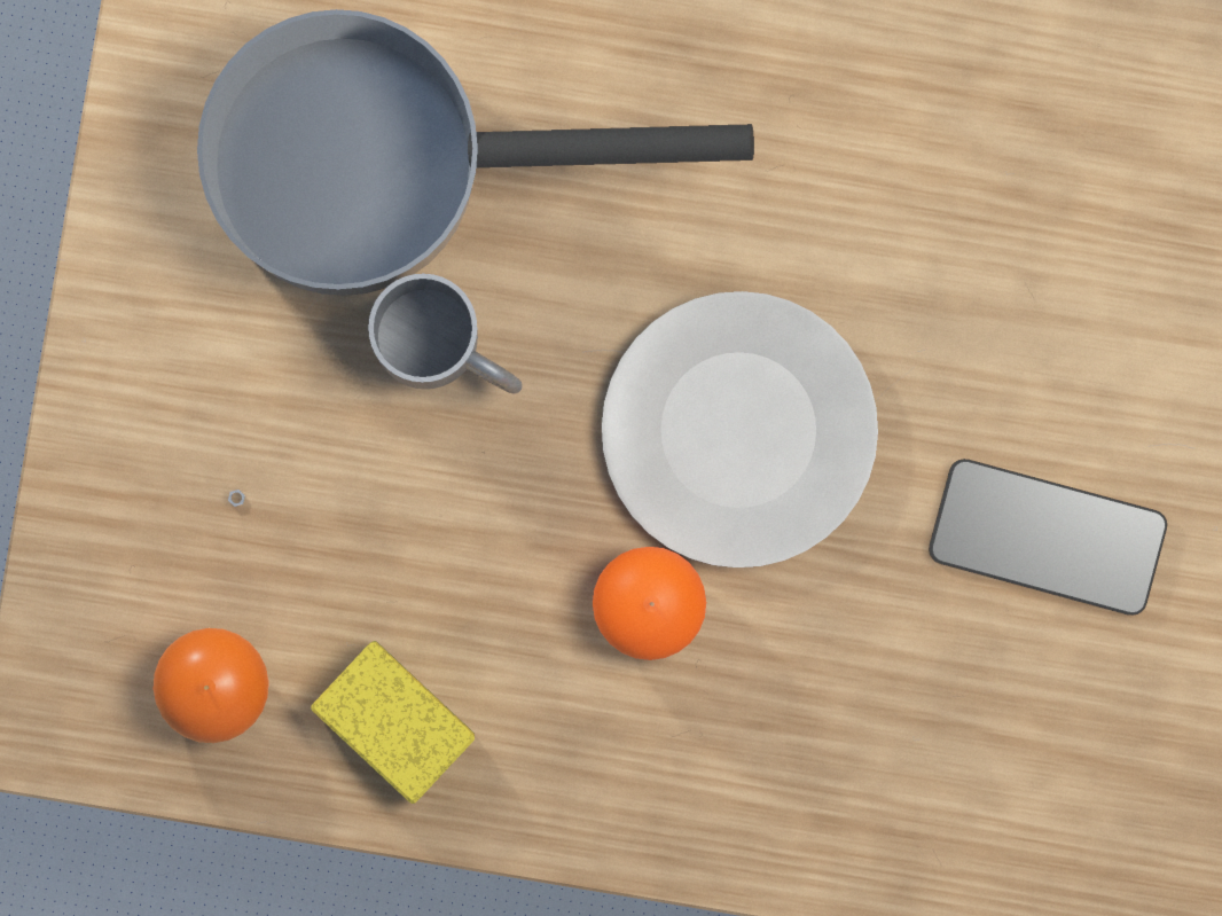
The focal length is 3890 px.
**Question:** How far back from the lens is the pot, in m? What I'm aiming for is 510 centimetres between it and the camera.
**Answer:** approx. 2.45 meters

